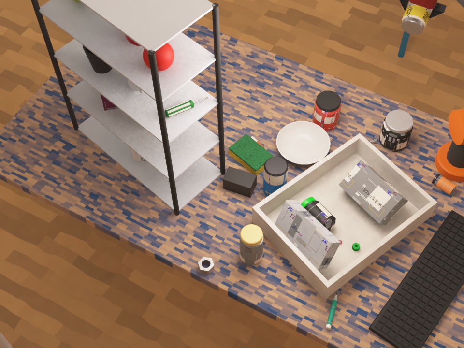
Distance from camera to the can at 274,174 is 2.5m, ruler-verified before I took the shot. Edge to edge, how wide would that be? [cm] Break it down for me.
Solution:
Depth = 250.0 cm (your figure)
Endpoints: (263, 176), (286, 177)
Apparent size = √((286 − 263)² + (177 − 176)²) = 23 px
Focal length ≈ 690 px
True size = depth × apparent size ÷ focal length = 250.0 × 23 ÷ 690 = 8.3 cm
